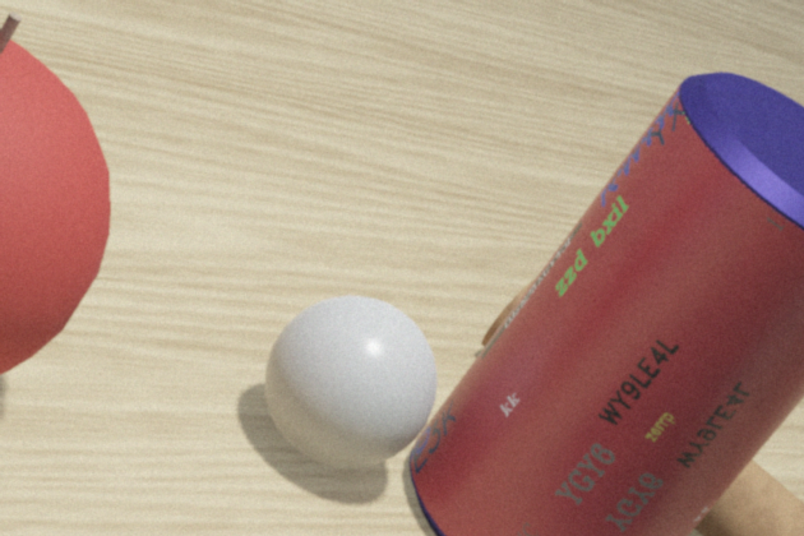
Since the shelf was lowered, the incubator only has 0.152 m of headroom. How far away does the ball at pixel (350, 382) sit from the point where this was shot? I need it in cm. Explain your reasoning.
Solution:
Real size ≈ 3.9 cm
Endpoints: (266, 382), (437, 382)
Size in pixels = 437 − 266 = 171 px
Focal length ≈ 2120 px
Depth = focal length × real size / size in pixels = 2120 × 3.9 / 171 = 48.4 cm
